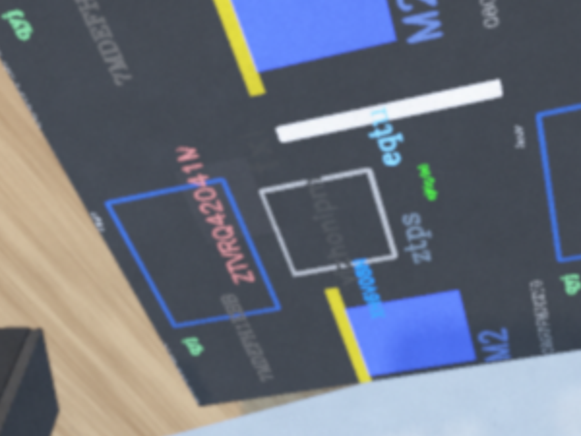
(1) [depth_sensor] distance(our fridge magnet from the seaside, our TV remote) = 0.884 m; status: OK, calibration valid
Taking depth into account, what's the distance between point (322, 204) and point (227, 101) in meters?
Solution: approx. 0.026 m
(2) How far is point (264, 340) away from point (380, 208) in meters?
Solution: approx. 0.041 m
